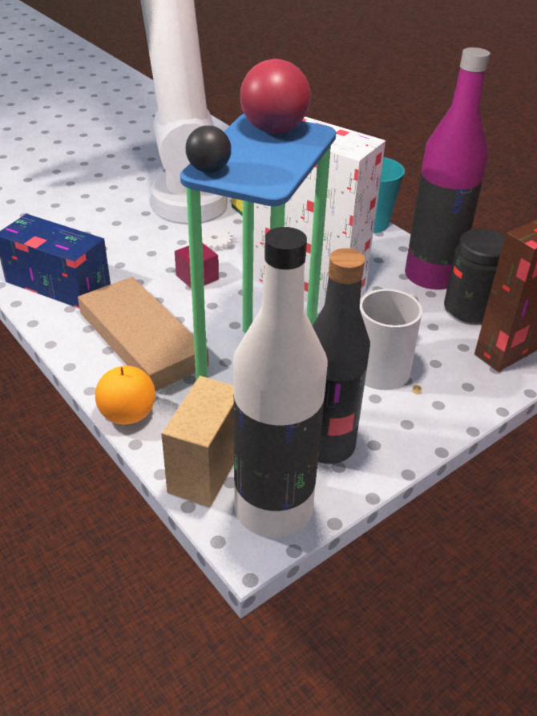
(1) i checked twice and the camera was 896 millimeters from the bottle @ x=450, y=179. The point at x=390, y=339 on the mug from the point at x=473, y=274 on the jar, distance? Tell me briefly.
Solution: Straight line: 170 millimeters.
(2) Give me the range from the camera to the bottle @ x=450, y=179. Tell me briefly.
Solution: From what you told me, 896 millimeters.
